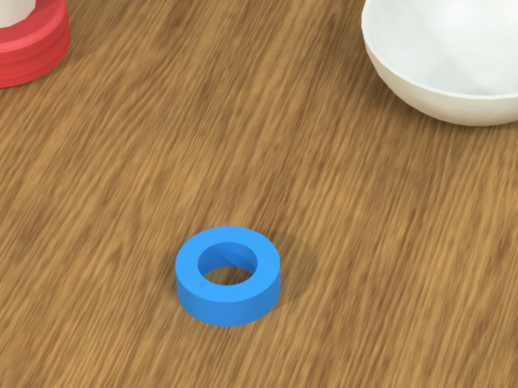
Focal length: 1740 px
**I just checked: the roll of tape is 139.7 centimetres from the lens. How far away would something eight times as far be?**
1117.6 centimetres

